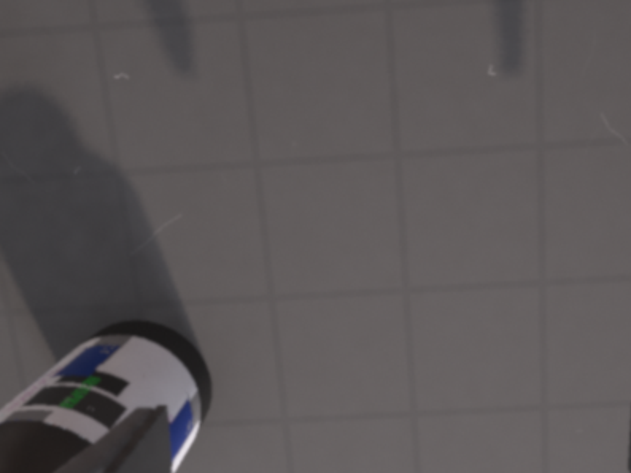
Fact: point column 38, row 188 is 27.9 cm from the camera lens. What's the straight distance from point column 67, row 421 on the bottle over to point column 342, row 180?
Approx. 12.5 cm.
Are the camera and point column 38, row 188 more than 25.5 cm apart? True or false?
True.
